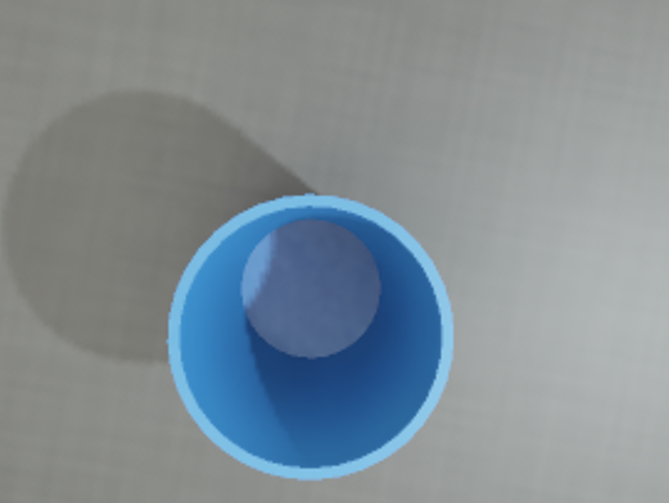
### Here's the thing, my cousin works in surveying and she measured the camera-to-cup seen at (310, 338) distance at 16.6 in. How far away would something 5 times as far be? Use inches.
83 in

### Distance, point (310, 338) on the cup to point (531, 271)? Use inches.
~2.8 in

